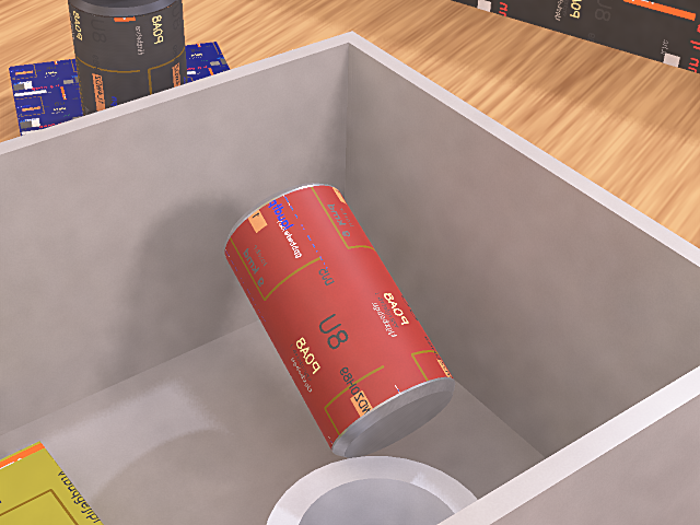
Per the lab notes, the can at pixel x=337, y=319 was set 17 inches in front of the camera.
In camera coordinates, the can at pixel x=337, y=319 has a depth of 17 inches.
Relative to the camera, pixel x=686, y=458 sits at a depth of 14.2 inches.
